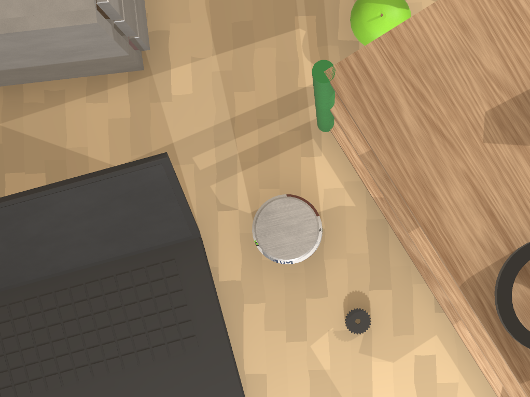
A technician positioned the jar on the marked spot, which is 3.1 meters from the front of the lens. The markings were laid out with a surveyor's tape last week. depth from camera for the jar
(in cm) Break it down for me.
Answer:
Distance from the camera = 310.0 cm (from the question)
So the depth is 310.0 cm.
